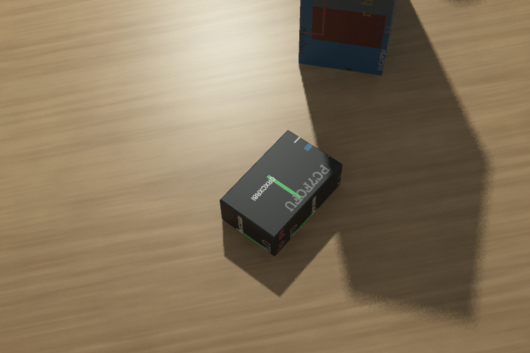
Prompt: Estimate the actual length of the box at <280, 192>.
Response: roughly 3 in

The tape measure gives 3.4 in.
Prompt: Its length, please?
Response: 3.4 in

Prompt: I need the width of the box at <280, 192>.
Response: roughly 2.3 in

